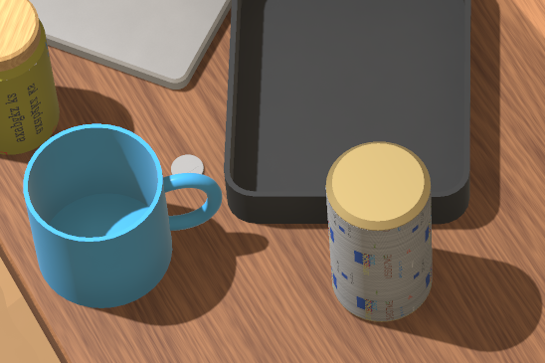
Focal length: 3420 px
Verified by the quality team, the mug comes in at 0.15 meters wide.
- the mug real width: 0.15 meters
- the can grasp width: 0.08 meters
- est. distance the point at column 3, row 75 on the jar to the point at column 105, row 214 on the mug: 0.16 meters
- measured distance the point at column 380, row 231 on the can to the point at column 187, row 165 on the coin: 0.28 meters
